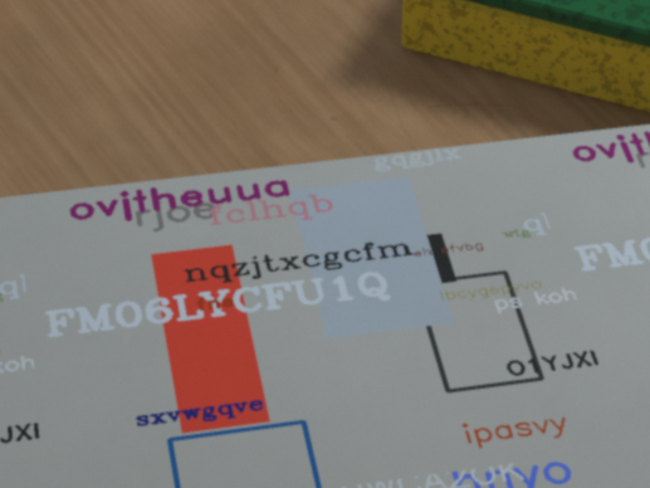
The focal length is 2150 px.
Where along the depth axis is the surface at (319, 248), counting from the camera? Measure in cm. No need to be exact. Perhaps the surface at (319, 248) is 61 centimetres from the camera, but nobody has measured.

I'd say 52 centimetres.

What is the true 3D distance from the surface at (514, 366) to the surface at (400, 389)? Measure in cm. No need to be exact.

Around 3 centimetres.

